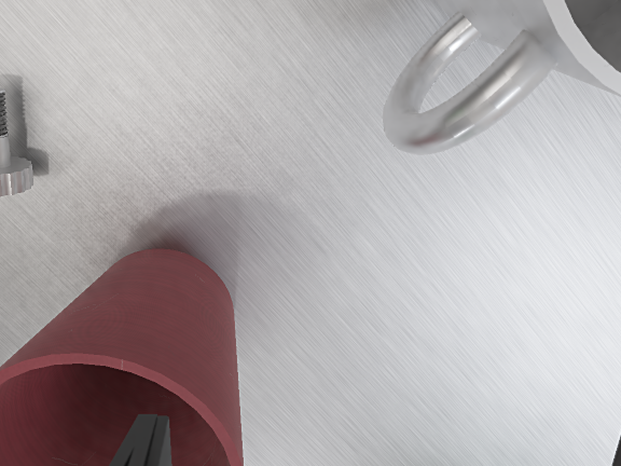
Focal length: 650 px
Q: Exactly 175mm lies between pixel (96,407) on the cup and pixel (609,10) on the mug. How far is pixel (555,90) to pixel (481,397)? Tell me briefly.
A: Going straight from pixel (555,90) to pixel (481,397) covers 100mm.
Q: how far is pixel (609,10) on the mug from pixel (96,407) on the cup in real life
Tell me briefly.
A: The straight-line distance between pixel (96,407) on the cup and pixel (609,10) on the mug is 175mm.
